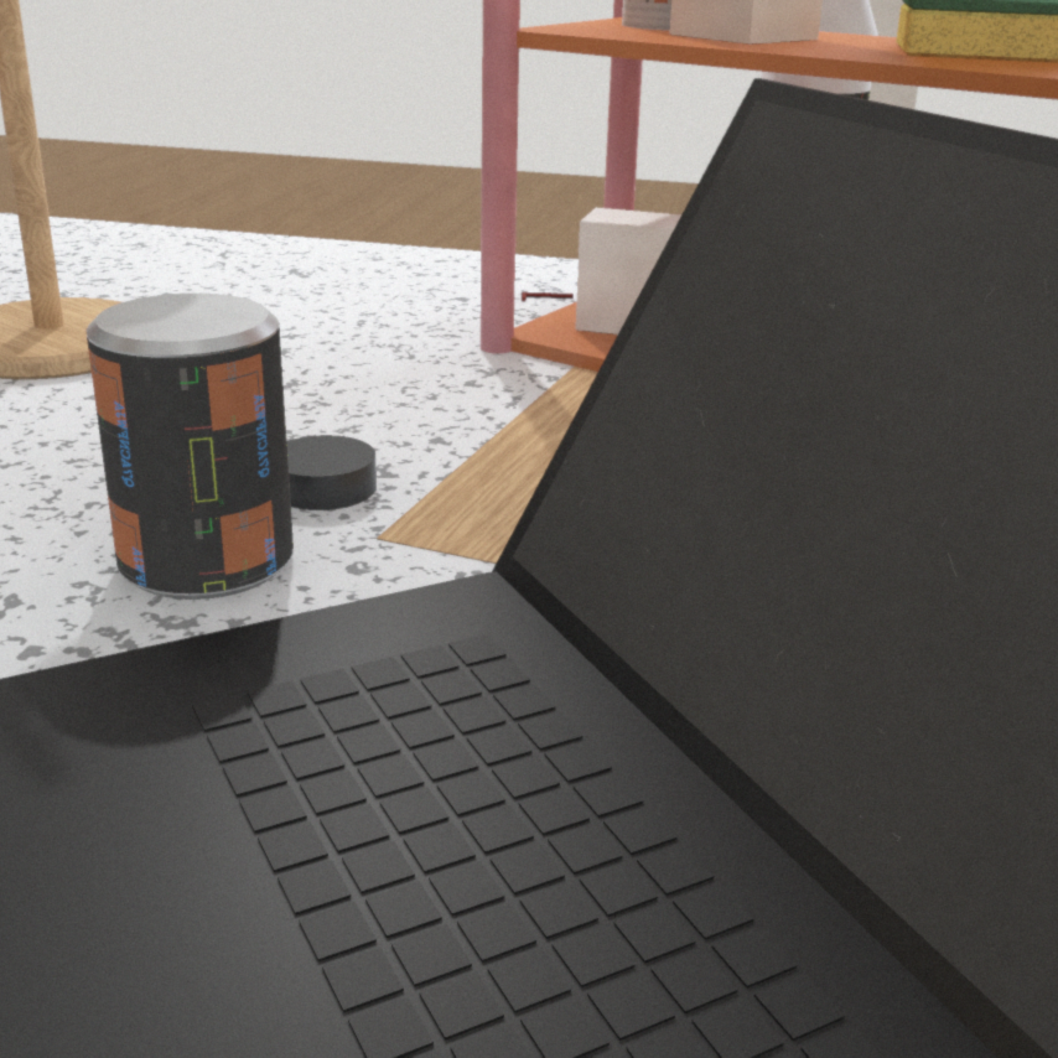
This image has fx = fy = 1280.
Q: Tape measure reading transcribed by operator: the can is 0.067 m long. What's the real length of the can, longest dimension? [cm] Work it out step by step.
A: True size = 6.7 cm (as stated)
So the length is 6.7 cm.
